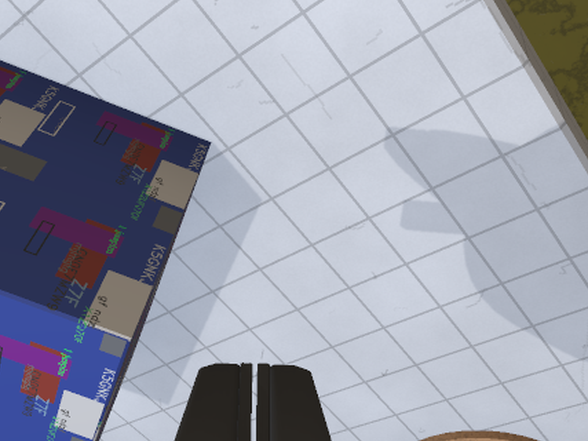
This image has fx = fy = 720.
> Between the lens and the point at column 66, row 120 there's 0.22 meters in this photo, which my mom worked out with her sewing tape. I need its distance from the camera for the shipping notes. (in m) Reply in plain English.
From what you told me, 0.22 meters.
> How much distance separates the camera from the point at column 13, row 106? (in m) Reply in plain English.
0.22 meters.
